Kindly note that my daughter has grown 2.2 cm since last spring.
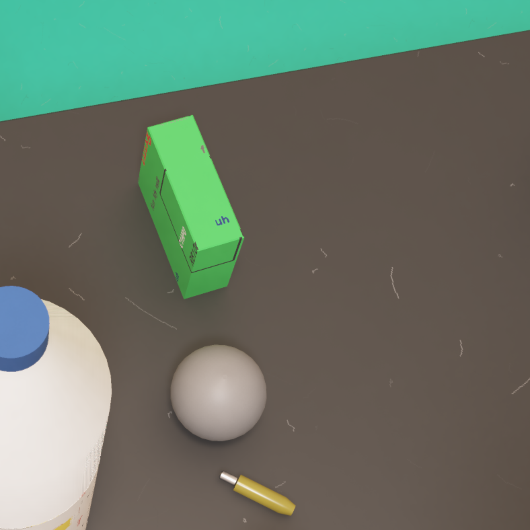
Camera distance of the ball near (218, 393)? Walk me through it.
Physical span ≈ 5.5 cm
Opposite edges: (176, 414), (261, 371)
Span in the image = sqrt((261 - 176)^2 + (414 - 371)^2) = 95 px
Focal length ≈ 1410 px
Depth = focal length * physical span / span in the image = 1410 * 5.5 / 95 = 81.6 cm
